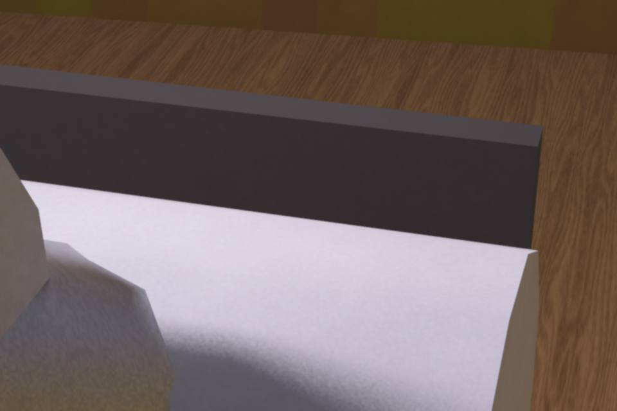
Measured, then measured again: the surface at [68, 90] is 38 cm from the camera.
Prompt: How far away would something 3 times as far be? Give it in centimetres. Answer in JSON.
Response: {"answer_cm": 114}

